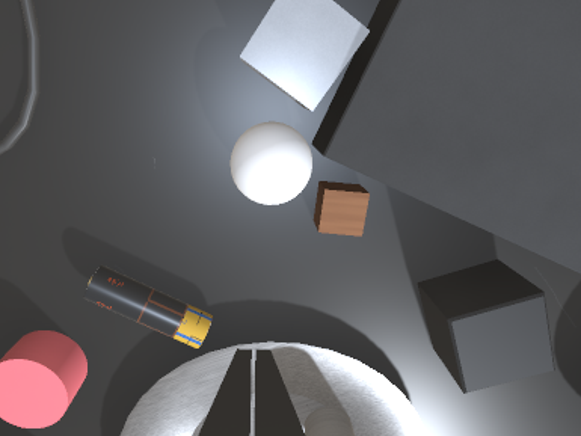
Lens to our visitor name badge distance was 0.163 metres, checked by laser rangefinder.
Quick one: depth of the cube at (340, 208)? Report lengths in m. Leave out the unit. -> 0.225
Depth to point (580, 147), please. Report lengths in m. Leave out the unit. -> 0.201
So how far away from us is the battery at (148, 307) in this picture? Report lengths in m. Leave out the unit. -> 0.234
